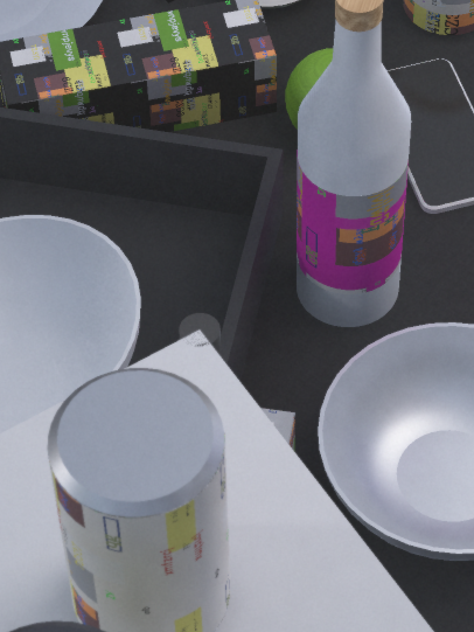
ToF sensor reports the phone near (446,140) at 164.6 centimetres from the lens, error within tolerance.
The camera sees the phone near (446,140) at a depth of 164.6 centimetres.
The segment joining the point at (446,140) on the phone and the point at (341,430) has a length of 29.4 centimetres.
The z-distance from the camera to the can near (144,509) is 77.1 centimetres.
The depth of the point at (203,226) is 160.7 centimetres.
